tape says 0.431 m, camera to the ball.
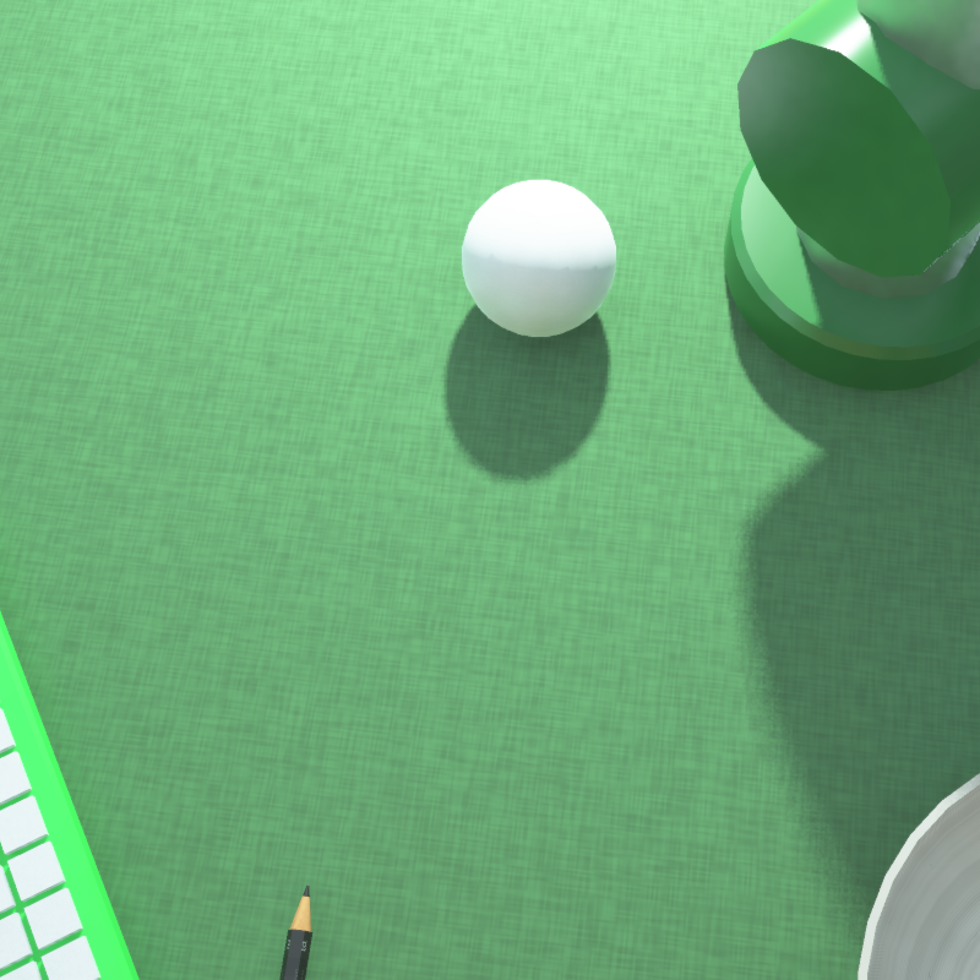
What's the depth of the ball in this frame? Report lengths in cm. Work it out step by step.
Distance from the camera = 43.1 cm (as stated)
No estimate is needed, so the answer is 43.1 cm.
